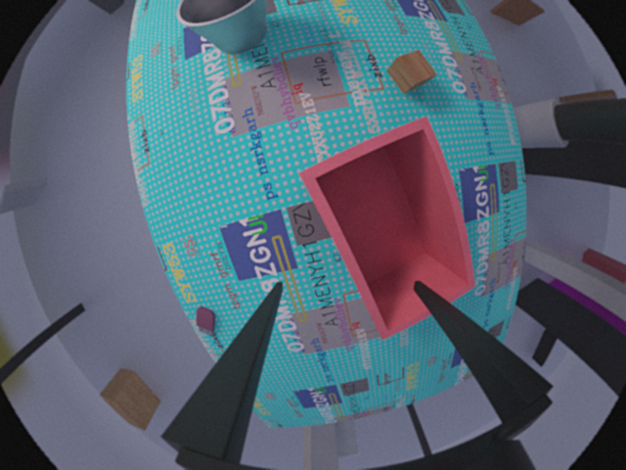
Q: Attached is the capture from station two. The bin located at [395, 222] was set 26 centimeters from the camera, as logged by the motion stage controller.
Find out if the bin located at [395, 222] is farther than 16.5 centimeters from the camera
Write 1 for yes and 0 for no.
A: 1
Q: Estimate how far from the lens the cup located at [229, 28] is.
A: 13.8 centimeters.
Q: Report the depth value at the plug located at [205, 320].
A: 29 centimeters.
